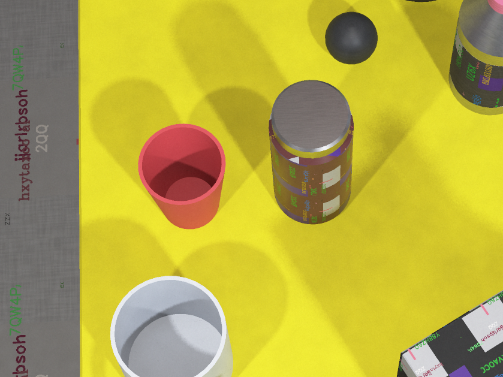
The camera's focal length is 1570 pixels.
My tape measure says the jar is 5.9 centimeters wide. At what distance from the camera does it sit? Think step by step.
True size ≈ 5.9 cm (as stated)
Opposite edges: (270, 151), (352, 151)
Size in pixels = 352 - 270 = 82 px
Depth = focal length * true size / size in pixels = 1570 * 5.9 / 82 = 113.0 cm
